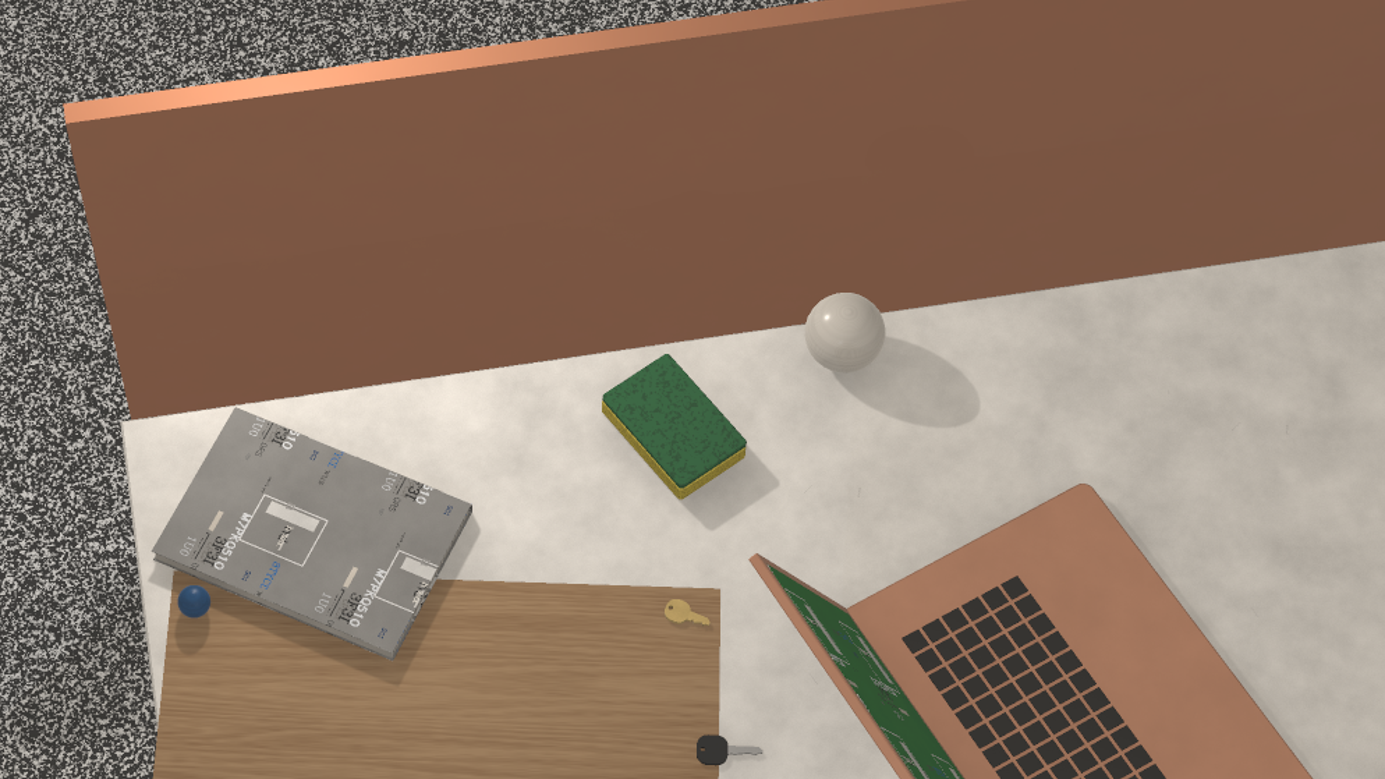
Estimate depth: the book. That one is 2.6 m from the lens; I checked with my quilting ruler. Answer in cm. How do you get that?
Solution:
Distance from the camera = 260.0 cm (given)
So the depth is 260.0 cm.
